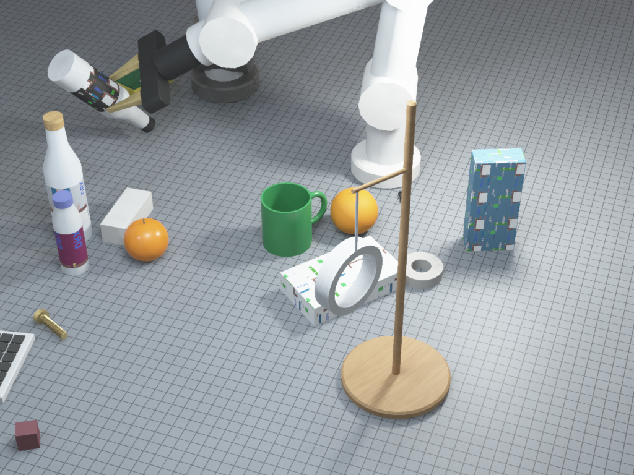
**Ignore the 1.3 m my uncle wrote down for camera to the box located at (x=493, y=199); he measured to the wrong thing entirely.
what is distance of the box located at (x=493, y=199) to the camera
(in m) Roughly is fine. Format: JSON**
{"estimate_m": 1.7}

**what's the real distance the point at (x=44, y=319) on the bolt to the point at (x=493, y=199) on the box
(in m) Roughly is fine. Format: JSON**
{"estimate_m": 0.7}

